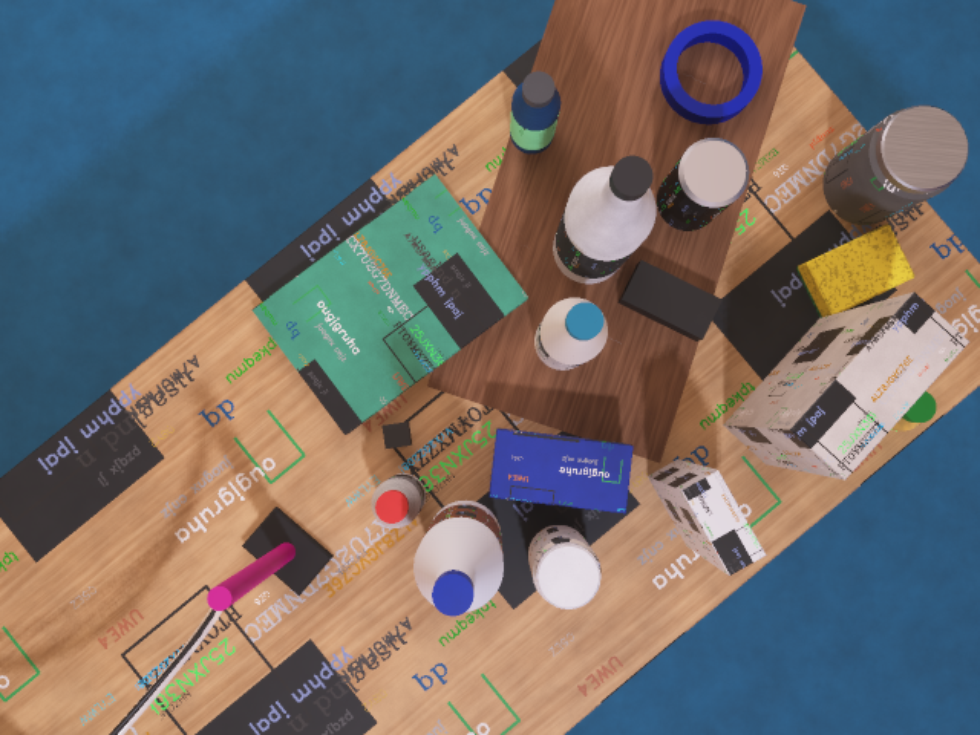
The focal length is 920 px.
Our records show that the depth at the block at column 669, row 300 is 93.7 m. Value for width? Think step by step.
93.7 m can't be right, so I'll go by the picture.
Distance from the camera ≈ 93.7 cm
Endpoints: (659, 321), (681, 279)
Size in the image = sqrt((681 - 659)^2 + (321 - 279)^2) = 47 px
Real size = distance from the camera * size in the image / focal length = 93.7 * 47 / 920 = 4.8 cm
